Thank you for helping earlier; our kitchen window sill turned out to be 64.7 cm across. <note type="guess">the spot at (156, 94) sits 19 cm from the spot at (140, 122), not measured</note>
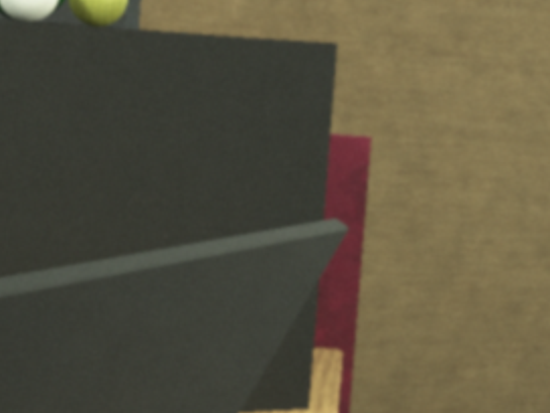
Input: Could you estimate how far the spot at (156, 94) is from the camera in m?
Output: About 1.28 m.
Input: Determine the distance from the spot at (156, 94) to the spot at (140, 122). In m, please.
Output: 0.02 m or so.
